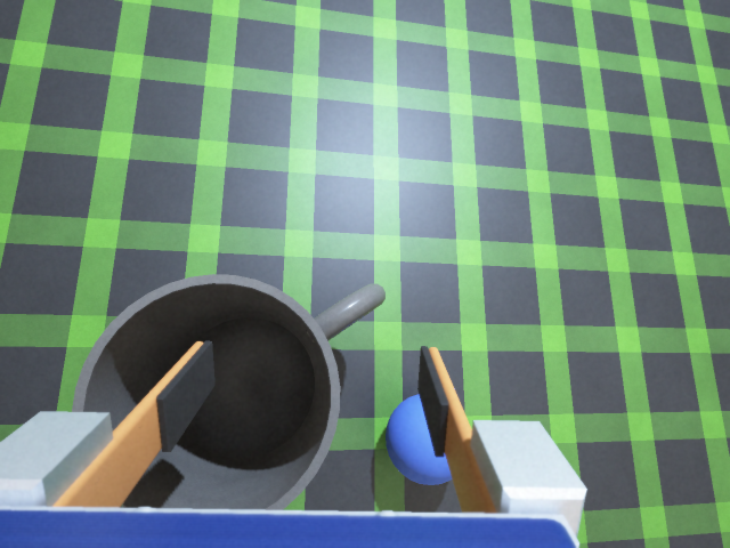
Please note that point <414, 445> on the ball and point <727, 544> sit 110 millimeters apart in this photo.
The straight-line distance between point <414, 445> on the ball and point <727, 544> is 110 millimeters.
